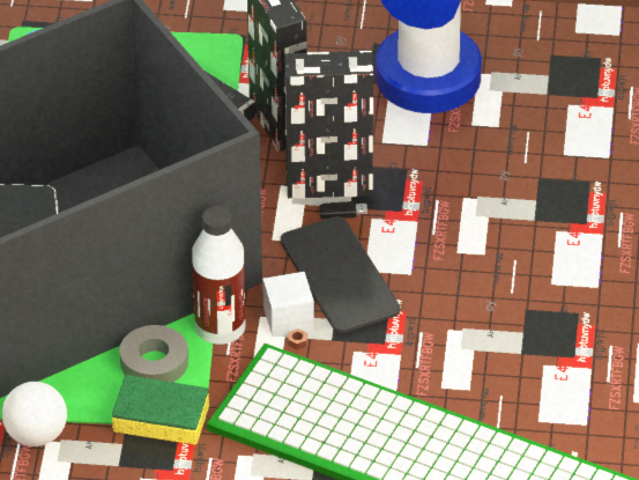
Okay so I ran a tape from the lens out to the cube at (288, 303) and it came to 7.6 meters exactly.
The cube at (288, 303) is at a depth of 7.6 meters.
